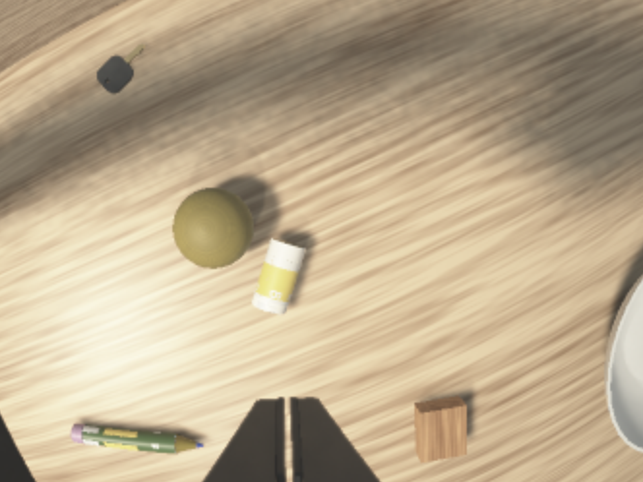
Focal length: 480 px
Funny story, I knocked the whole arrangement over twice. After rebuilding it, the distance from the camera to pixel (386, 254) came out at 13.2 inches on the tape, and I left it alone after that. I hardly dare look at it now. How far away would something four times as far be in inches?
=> That comes to 52.8 inches.
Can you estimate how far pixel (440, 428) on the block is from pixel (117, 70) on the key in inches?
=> Straight line: 14 inches.
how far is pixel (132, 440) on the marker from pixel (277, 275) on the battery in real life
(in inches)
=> I get 6.8 inches.
